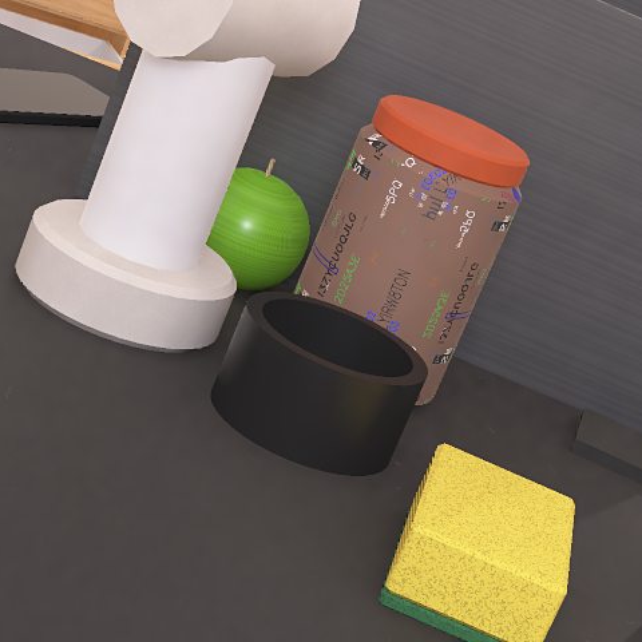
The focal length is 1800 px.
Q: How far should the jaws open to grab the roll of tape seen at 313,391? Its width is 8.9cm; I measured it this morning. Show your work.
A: Actual span: about 8.9 cm (given)
Answer: 8.9 cm
